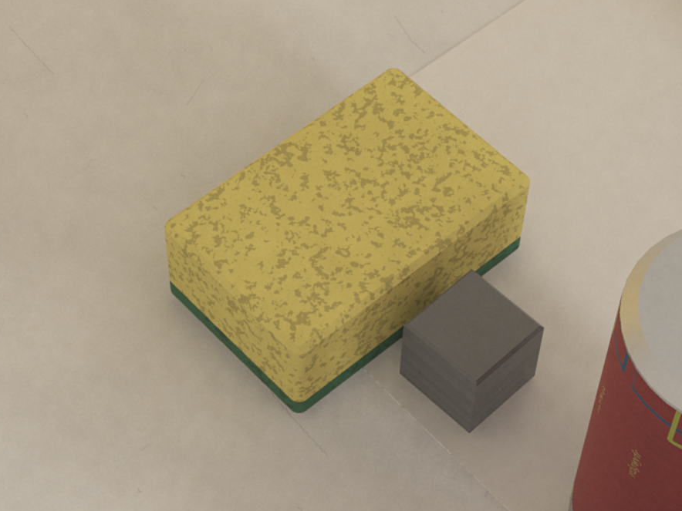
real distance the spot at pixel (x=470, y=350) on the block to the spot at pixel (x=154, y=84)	17 centimetres
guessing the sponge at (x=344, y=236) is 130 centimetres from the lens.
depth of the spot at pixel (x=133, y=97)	67 centimetres
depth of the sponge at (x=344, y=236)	59 centimetres
